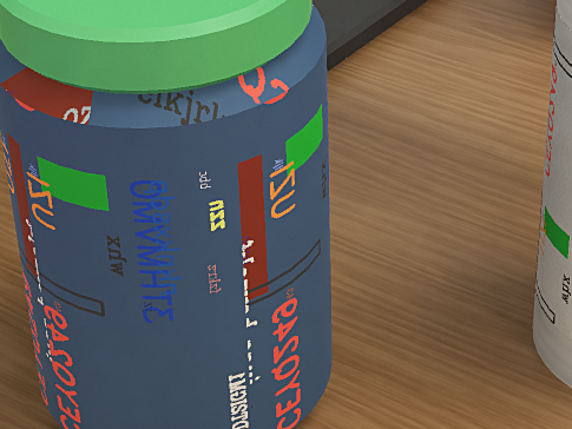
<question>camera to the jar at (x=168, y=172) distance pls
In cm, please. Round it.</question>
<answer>32 cm</answer>
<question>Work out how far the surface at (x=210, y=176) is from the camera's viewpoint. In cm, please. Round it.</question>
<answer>32 cm</answer>
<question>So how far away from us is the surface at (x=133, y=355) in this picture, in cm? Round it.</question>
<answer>35 cm</answer>
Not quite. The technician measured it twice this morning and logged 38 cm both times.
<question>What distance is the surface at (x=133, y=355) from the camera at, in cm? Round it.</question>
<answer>38 cm</answer>
